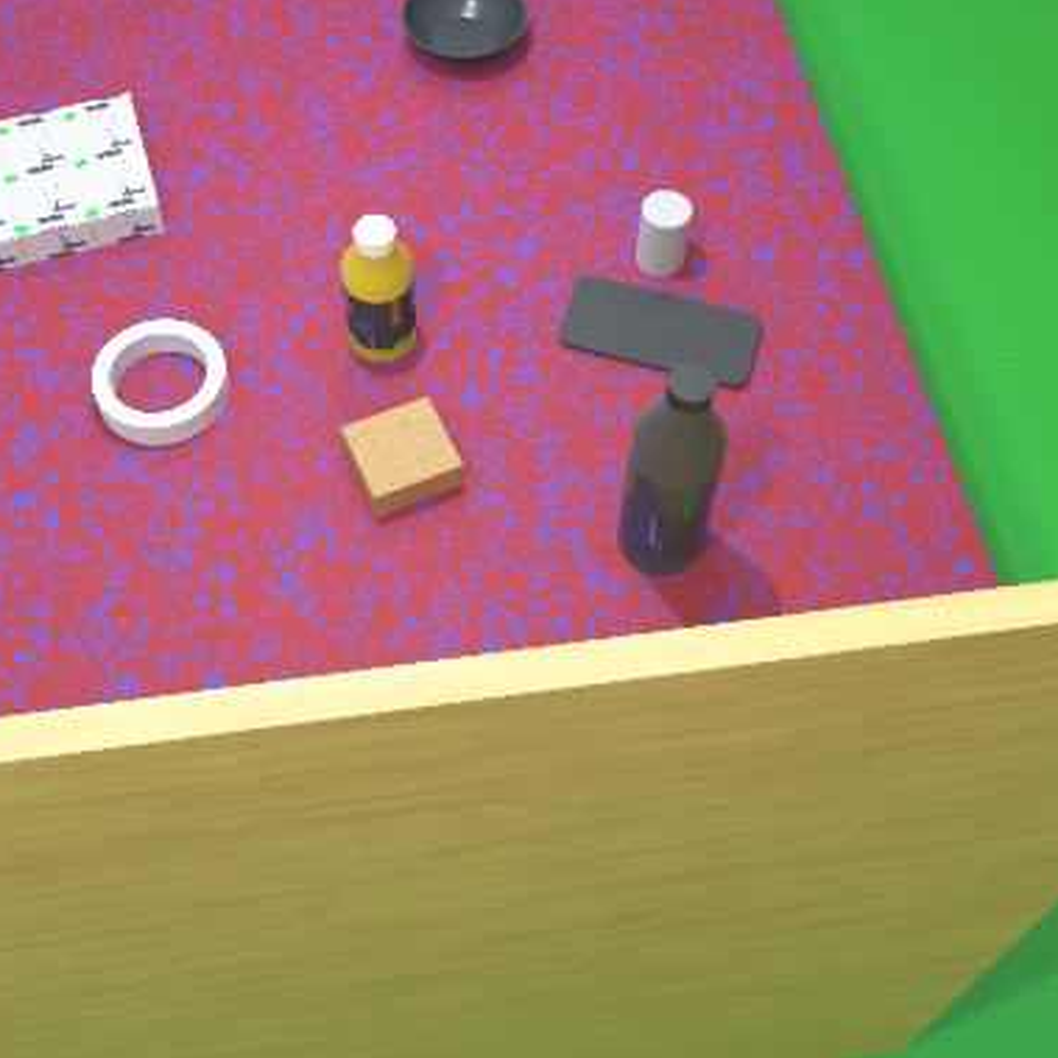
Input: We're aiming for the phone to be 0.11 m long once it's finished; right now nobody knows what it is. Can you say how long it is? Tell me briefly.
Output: 0.15 m or so.
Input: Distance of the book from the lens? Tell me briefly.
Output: Roughly 1.26 m.
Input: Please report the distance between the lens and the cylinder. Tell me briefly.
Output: About 1.2 m from the camera.
